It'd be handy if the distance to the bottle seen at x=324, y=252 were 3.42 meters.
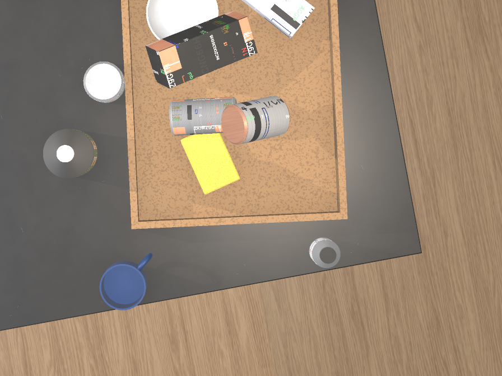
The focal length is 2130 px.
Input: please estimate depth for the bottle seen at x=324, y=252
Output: 3.85 meters
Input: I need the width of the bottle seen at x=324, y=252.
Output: 0.05 meters
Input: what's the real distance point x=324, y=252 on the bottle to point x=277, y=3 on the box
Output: 0.47 meters
